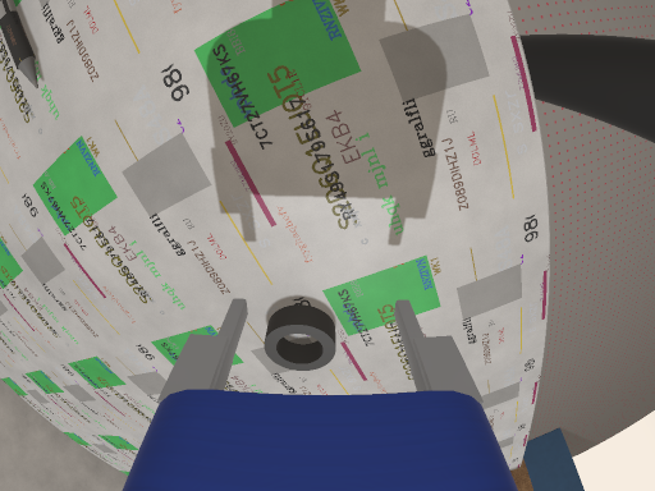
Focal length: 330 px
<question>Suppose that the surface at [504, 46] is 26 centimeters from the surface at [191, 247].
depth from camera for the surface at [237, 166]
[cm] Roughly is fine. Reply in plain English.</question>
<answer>Along the camera's viewing axis, the surface at [237, 166] is 20 centimeters out.</answer>
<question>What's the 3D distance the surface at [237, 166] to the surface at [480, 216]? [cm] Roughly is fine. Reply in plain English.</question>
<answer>The surface at [237, 166] and the surface at [480, 216] are 17 centimeters apart.</answer>
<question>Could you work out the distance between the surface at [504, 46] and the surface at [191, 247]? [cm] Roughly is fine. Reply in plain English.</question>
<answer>Going straight from the surface at [504, 46] to the surface at [191, 247] covers 26 centimeters.</answer>
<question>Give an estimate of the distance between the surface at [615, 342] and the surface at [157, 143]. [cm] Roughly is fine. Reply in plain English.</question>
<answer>The direct distance between the surface at [615, 342] and the surface at [157, 143] works out to 297 centimeters.</answer>
